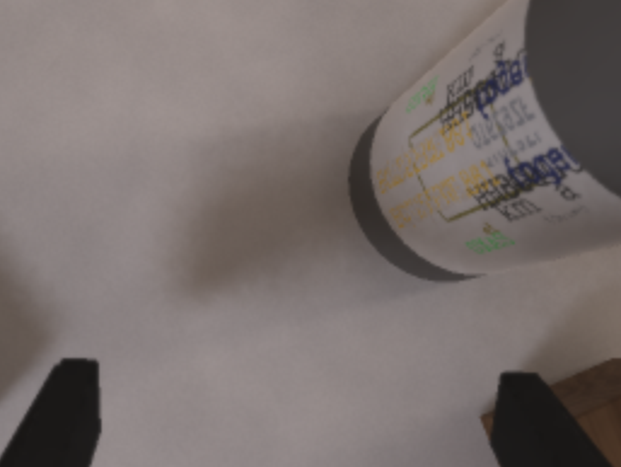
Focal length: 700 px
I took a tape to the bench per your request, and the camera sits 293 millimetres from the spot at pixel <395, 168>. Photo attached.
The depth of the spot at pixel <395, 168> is 293 millimetres.
